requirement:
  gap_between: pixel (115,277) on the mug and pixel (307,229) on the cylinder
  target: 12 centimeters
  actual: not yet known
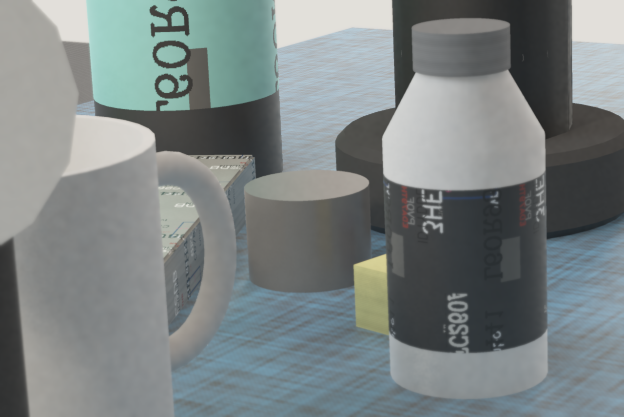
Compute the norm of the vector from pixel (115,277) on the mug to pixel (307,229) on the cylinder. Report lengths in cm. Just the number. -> 20
